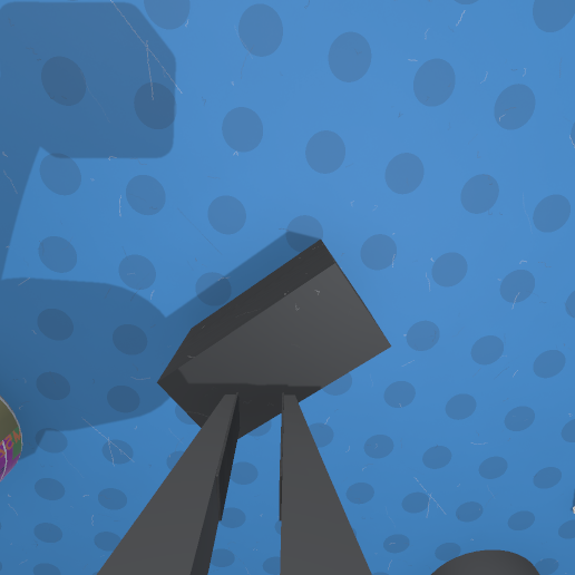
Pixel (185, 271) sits 17.3 cm from the camera.
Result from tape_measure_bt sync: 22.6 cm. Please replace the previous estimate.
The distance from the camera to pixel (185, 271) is 22.6 cm.
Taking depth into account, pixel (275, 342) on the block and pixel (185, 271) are 9.3 cm apart.
